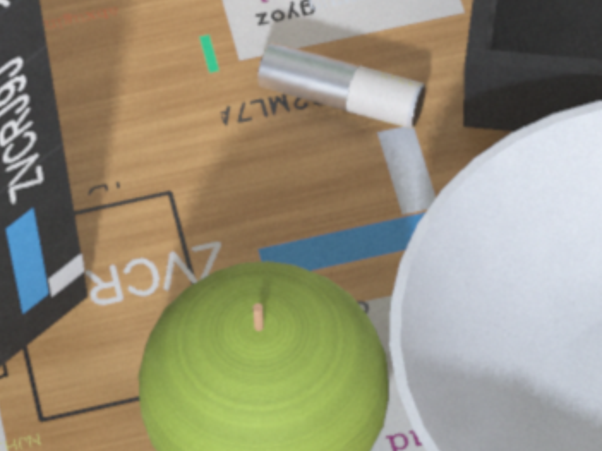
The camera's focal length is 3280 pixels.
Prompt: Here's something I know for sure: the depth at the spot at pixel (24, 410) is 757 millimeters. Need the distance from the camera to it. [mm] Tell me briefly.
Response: It's 757 millimeters away.

